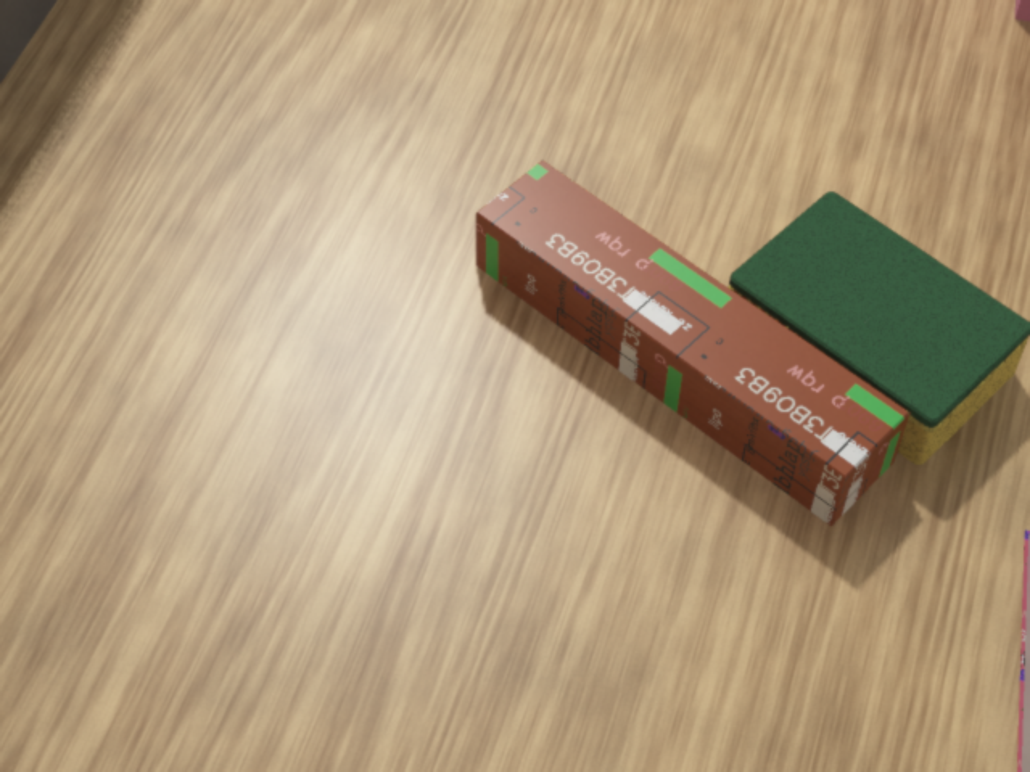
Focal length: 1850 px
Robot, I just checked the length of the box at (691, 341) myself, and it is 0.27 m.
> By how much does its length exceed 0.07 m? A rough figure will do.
Going by the figure you gave, it's 0.2 m.
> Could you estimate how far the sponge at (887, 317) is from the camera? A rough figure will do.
1.03 m from the camera.
